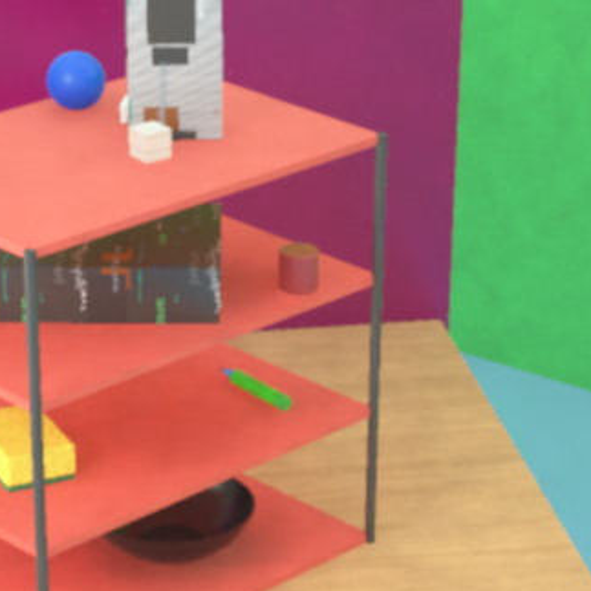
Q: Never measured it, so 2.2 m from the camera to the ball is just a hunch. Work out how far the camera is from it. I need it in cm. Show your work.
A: Actual size ≈ 5.5 cm
Edges: (54, 60), (96, 101)
Size in the image = √((96 - 54)² + (101 - 60)²) = 59 px
Focal length ≈ 2420 px
Depth = focal length · actual size / size in the image = 2420 · 5.5 / 59 = 225.6 cm
